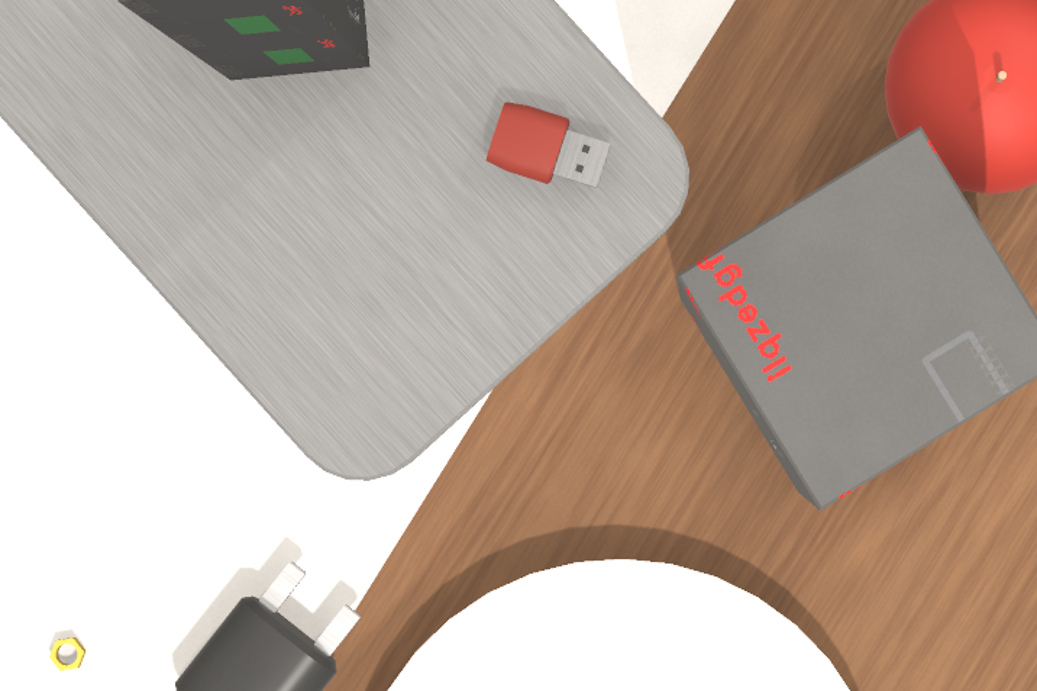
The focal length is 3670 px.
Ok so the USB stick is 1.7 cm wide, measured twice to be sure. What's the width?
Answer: 1.7 cm
